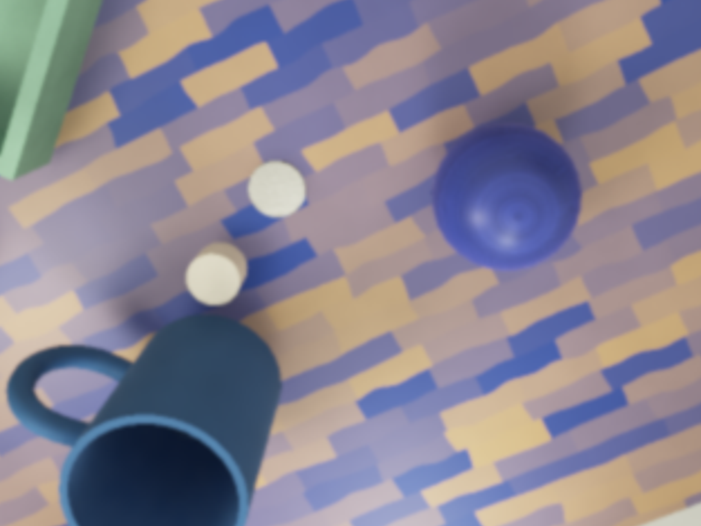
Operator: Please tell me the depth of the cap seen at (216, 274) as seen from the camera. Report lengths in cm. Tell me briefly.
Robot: Close to 30.8 centimeters.
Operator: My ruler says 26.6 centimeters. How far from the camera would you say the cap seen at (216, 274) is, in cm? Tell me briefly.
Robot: 26.6 centimeters, going by the figure you gave.
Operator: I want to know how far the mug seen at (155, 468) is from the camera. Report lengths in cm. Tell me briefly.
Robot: Depth: 27.8 centimeters.
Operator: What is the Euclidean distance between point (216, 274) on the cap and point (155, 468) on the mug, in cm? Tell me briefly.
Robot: I get 7.7 centimeters.
